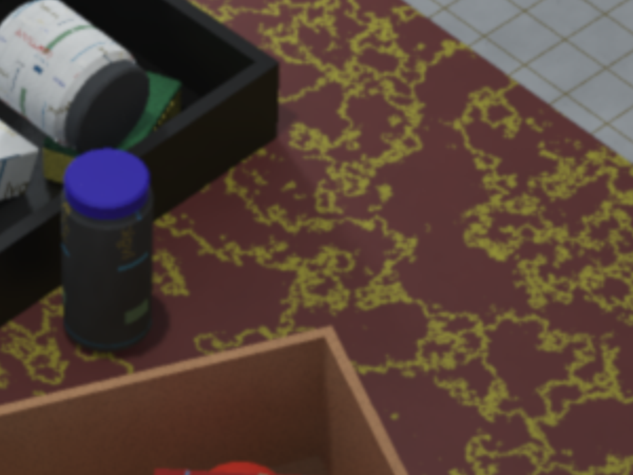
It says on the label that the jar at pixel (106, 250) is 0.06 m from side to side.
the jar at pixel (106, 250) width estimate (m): 0.06
